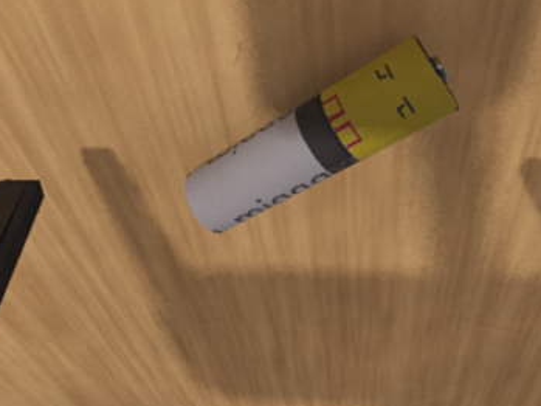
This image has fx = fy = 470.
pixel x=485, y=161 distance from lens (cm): 13.5
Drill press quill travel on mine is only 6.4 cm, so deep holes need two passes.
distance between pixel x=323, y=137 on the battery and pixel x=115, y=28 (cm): 5.2
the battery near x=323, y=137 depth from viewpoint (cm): 10.3
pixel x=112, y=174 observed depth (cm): 13.1
